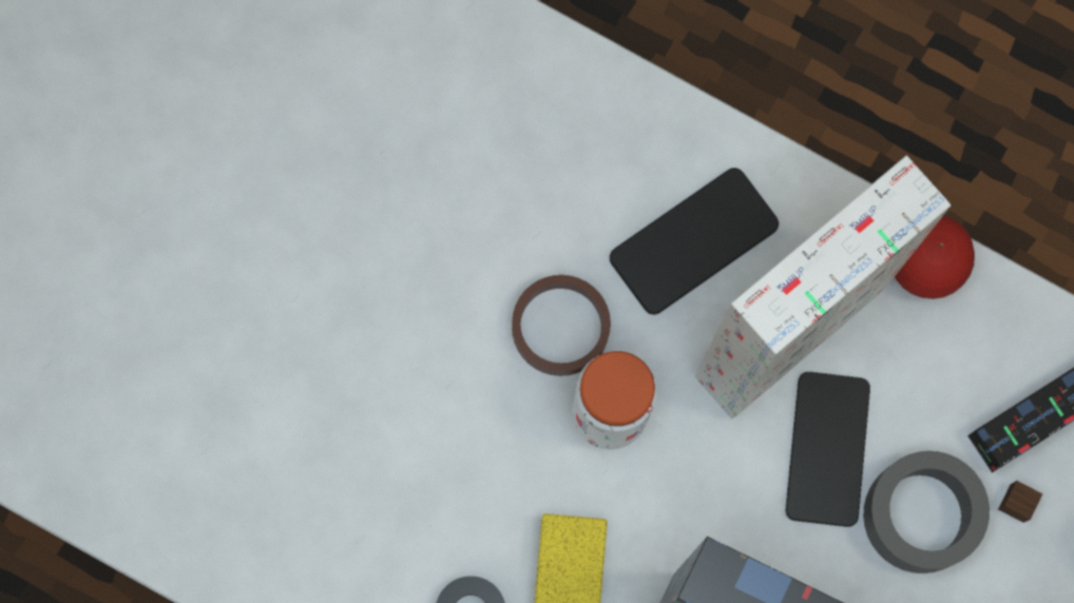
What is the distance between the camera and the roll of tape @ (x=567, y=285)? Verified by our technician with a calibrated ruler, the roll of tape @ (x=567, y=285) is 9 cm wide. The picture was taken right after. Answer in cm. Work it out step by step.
Actual size ≈ 9.0 cm (from the question)
Edges: (512, 325), (610, 325)
Size in the image = 610 - 512 = 98 px
Focal length ≈ 2160 px
Depth = focal length · actual size / size in the image = 2160 · 9.0 / 98 = 198.4 cm
